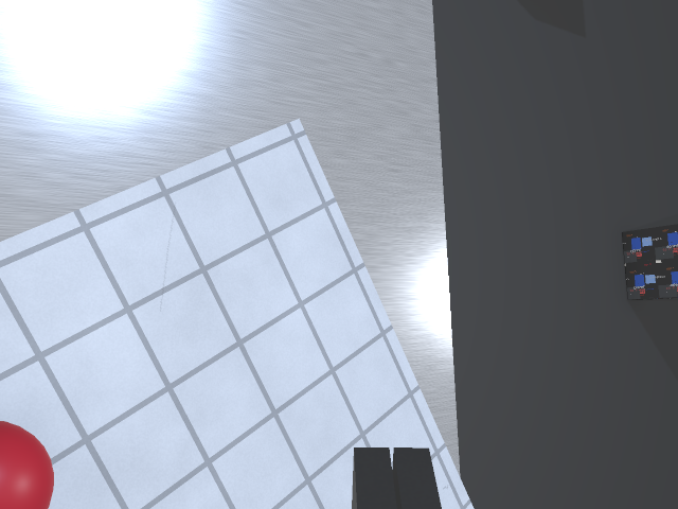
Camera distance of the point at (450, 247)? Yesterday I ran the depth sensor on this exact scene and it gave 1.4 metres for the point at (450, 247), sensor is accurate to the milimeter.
1.4 metres
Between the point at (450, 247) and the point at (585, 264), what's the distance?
0.492 metres
